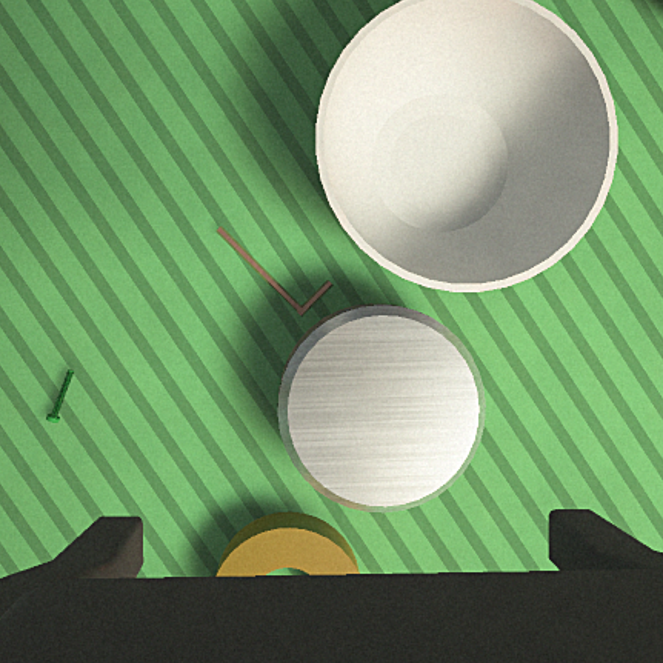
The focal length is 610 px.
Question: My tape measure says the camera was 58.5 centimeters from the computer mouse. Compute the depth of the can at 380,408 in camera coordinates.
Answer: ~24.5 centimeters

